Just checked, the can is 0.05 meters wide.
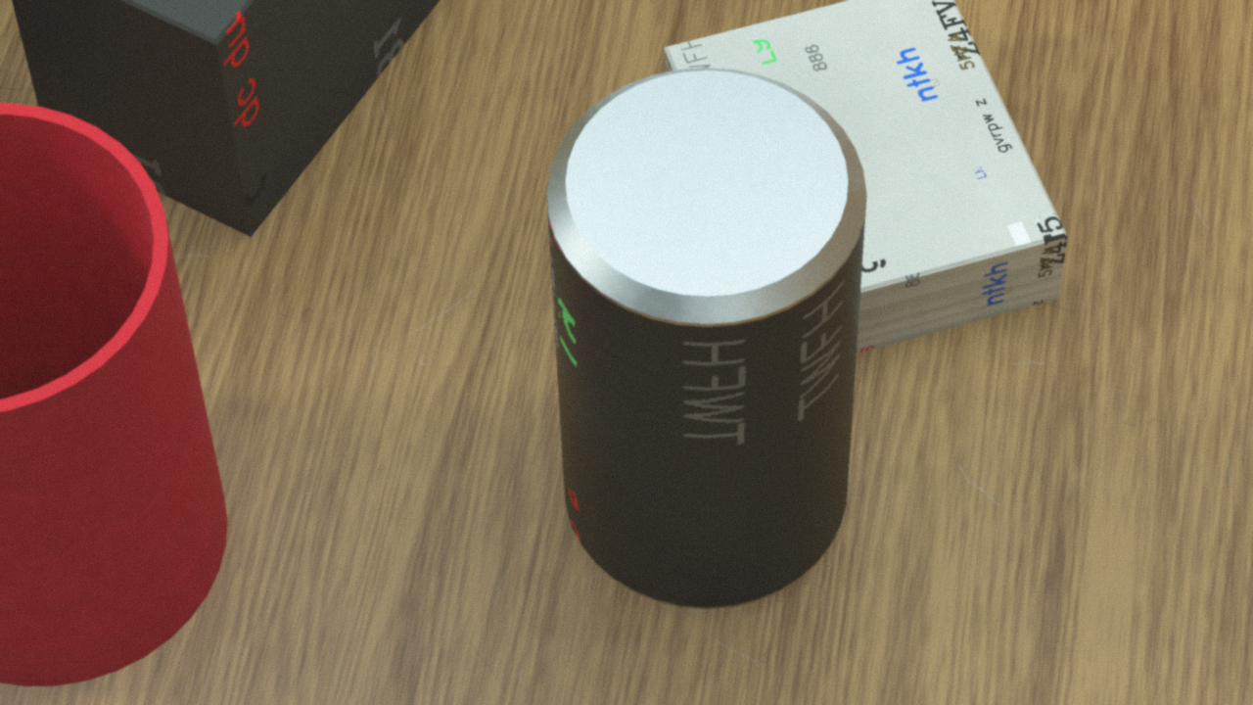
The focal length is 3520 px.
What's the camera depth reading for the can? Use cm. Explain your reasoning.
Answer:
Physical span ≈ 5.0 cm (from the question)
Opposite edges: (554, 328), (855, 348)
Span in pixels = √((855 − 554)² + (348 − 328)²) = 302 px
Distance from the camera = focal length × physical span ÷ span in pixels = 3520 × 5.0 ÷ 302 = 58.3 cm
